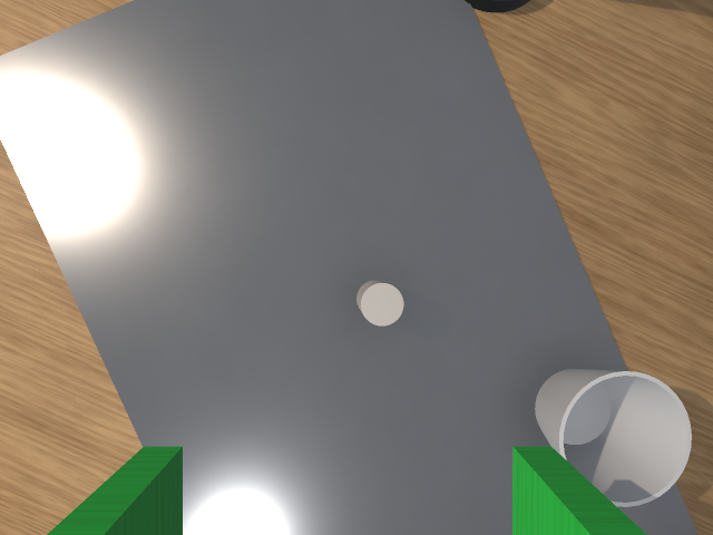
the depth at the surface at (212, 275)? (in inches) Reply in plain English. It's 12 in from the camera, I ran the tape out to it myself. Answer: In camera coordinates, the surface at (212, 275) has a depth of 12 in.
